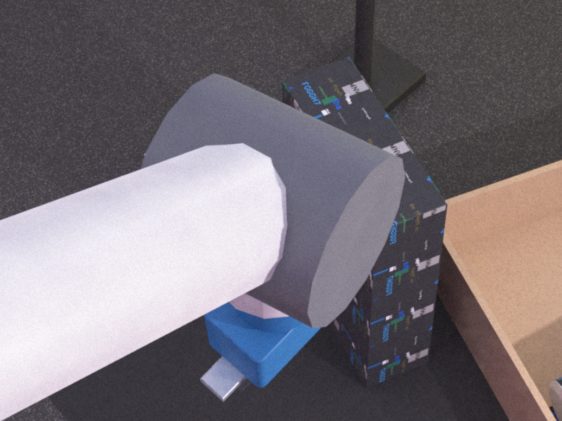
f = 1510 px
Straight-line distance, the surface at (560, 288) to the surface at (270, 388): 26.7cm.
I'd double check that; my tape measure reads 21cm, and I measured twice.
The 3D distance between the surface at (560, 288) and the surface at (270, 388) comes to 21cm.
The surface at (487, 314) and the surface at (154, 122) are 31.2cm apart.
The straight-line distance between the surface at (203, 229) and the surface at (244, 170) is 3.6cm.
